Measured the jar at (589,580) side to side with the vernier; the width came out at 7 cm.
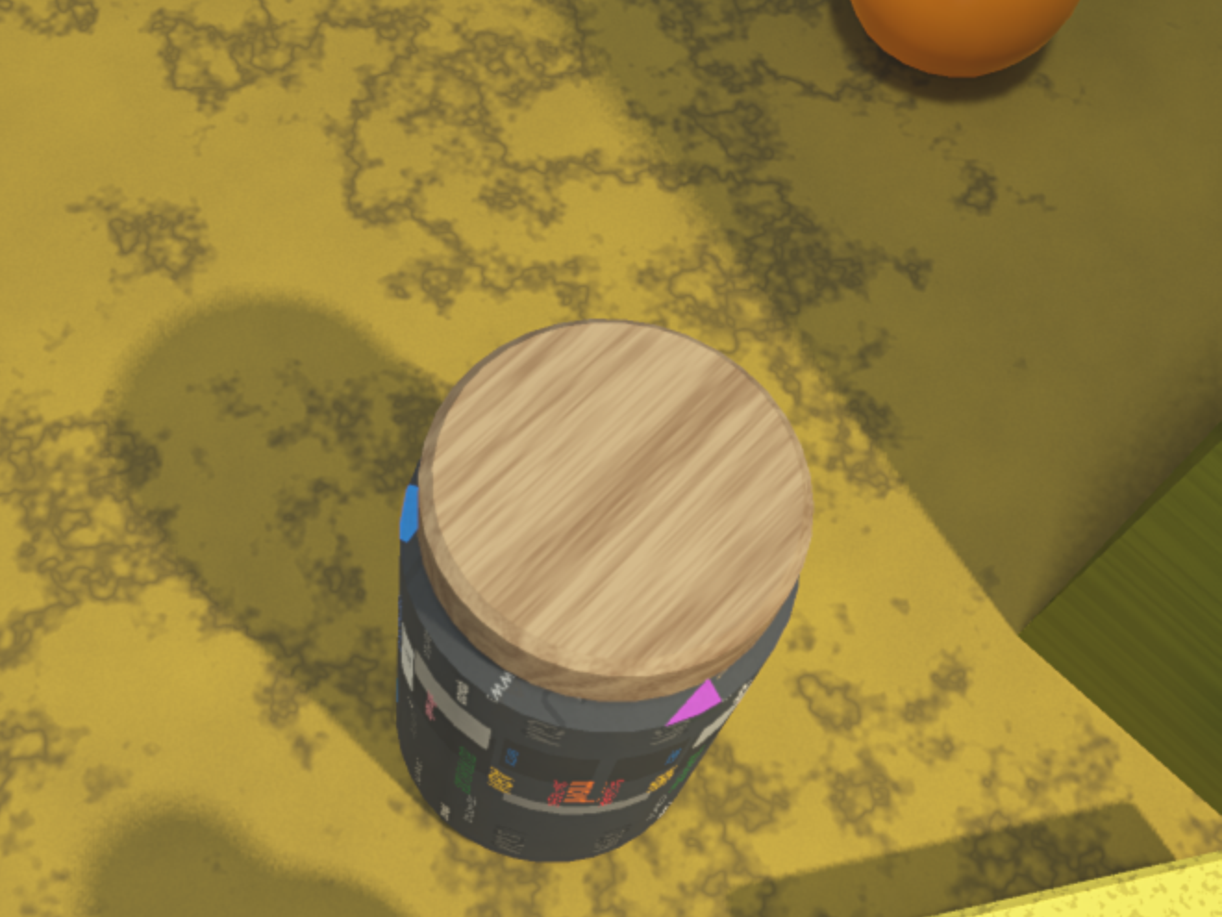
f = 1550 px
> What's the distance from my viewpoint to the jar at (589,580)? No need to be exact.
Roughly 26 cm.
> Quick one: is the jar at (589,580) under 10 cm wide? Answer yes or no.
Yes.
